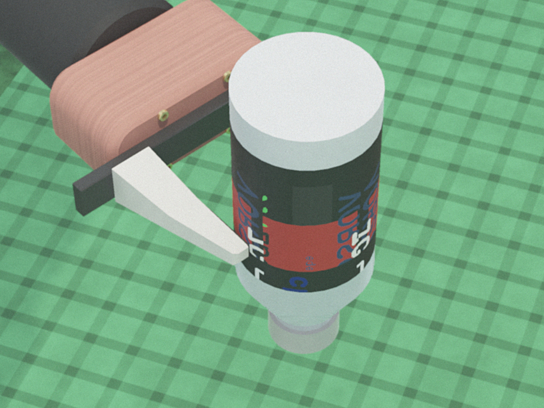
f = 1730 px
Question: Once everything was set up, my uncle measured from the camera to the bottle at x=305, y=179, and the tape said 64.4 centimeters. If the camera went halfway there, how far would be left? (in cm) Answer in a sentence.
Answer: It works out to 32.2 centimeters.

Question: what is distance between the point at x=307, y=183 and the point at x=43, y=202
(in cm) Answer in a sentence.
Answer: A string stretched from the point at x=307, y=183 to the point at x=43, y=202 would measure 176.2 centimeters.

